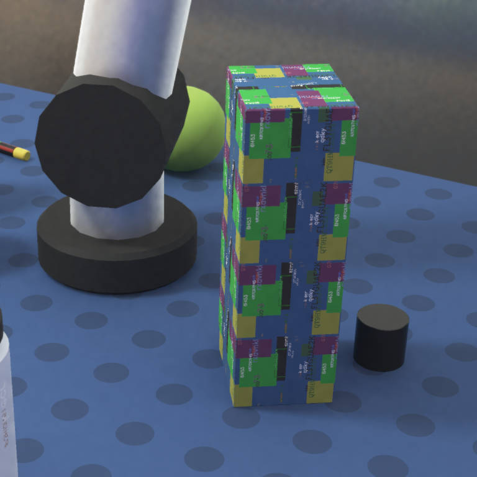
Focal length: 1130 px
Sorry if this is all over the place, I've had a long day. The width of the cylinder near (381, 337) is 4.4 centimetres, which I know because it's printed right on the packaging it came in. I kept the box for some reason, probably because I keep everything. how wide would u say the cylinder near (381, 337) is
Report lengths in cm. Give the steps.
True size ~ 4.4 cm (as stated)
So the width is 4.4 cm.
